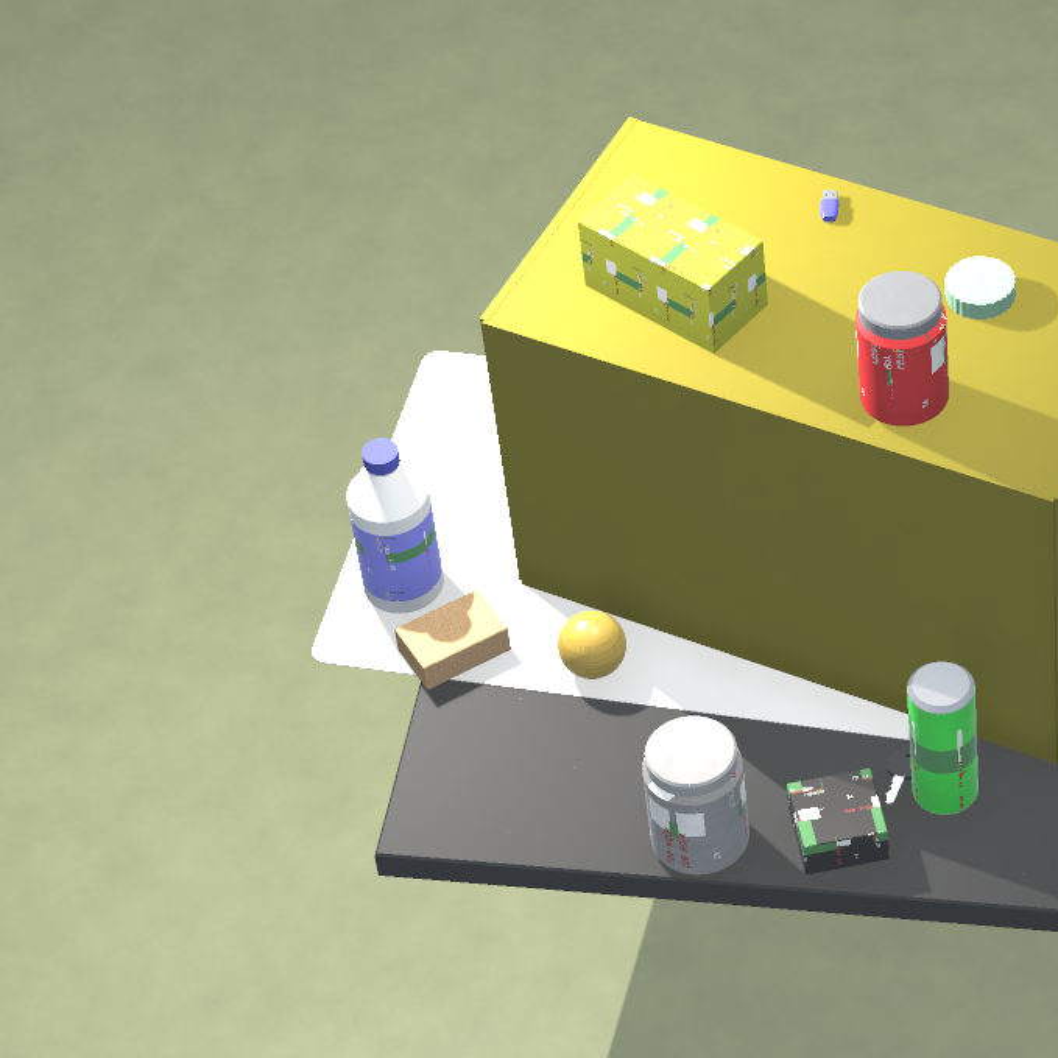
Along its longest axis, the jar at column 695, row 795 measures 0.13 metres.
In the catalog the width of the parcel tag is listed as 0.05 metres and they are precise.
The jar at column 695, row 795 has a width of 0.08 metres.
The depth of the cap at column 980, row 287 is 3.31 metres.
